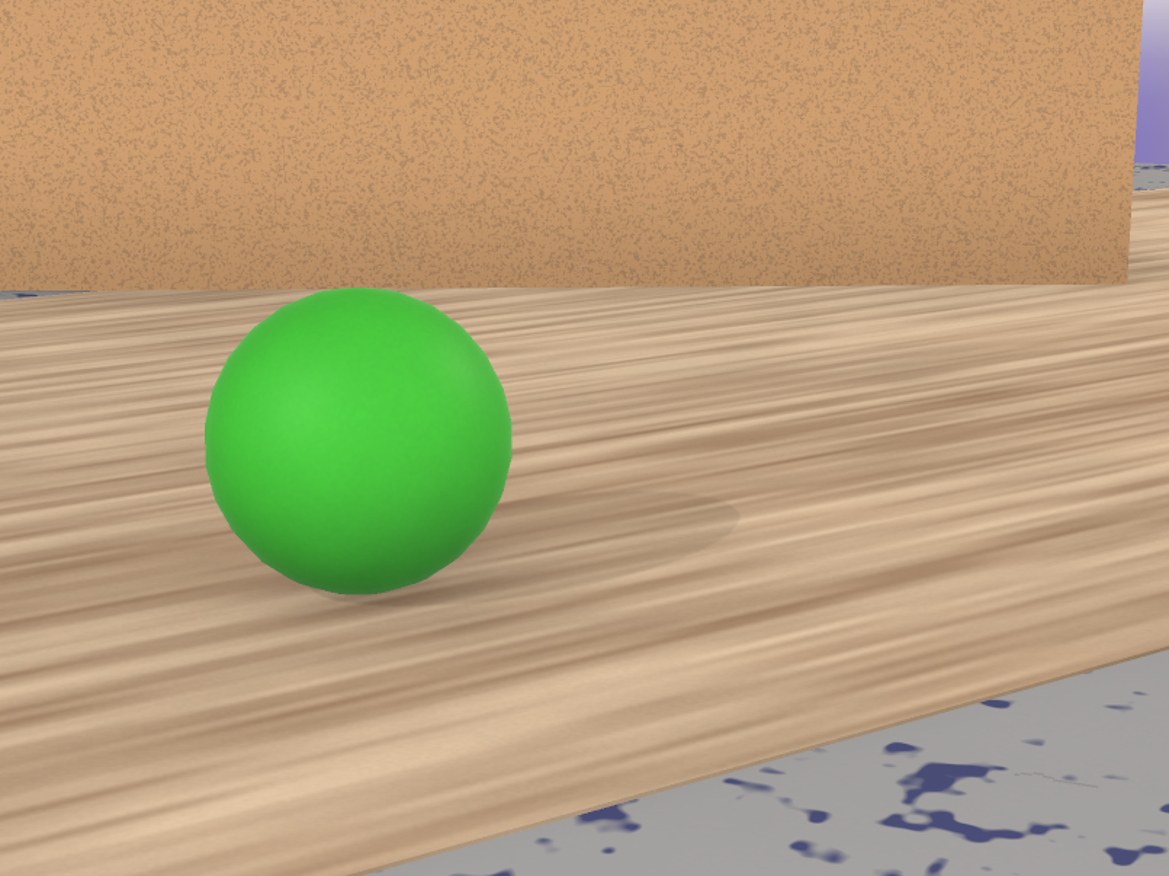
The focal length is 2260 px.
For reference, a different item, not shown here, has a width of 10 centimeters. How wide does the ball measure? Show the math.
Depth: about 28.2 cm
Endpoints: (205, 441), (510, 441)
Apparent size = 510 - 205 = 305 px
Physical size = depth * apparent size / focal length = 28.2 * 305 / 2260 = 3.8 cm
